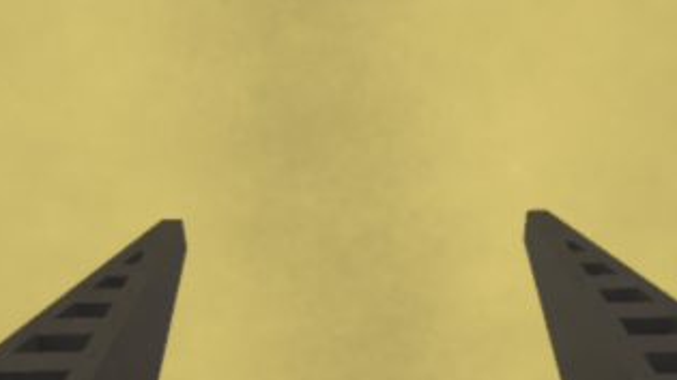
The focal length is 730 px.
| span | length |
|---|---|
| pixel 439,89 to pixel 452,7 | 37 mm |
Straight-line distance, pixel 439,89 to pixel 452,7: 37 mm.
